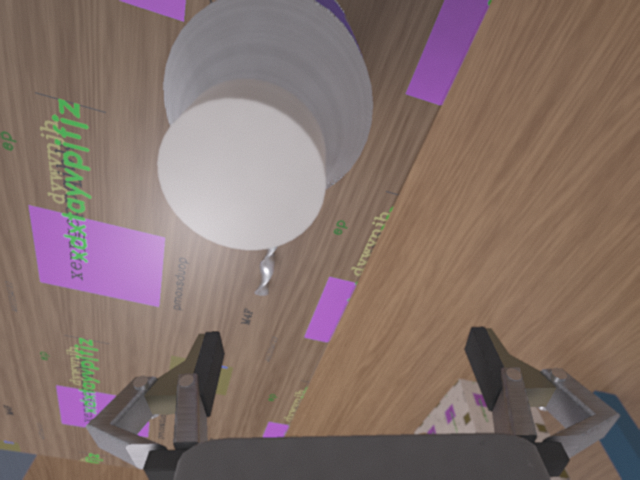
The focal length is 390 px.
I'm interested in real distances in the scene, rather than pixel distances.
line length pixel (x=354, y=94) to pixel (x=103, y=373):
32.9 centimetres.
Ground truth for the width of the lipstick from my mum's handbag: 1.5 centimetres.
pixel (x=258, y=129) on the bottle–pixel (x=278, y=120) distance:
0.4 centimetres.
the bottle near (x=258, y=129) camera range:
6.5 centimetres.
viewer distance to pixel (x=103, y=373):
32.2 centimetres.
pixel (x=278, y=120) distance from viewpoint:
6.4 centimetres.
